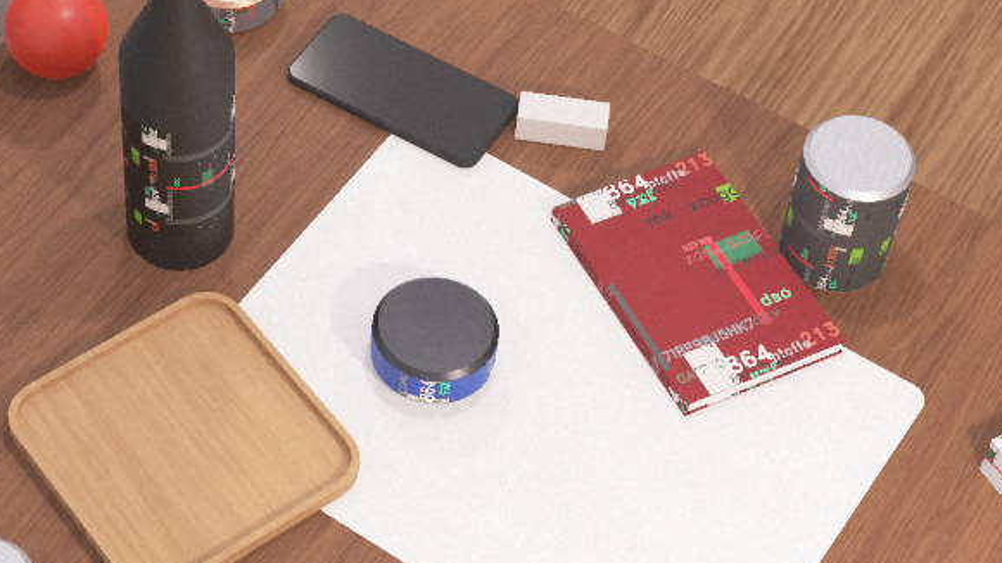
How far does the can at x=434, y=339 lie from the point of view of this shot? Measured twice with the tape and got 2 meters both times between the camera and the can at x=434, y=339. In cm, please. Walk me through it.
Distance = 200.0 cm, as given
So the depth is 200.0 cm.
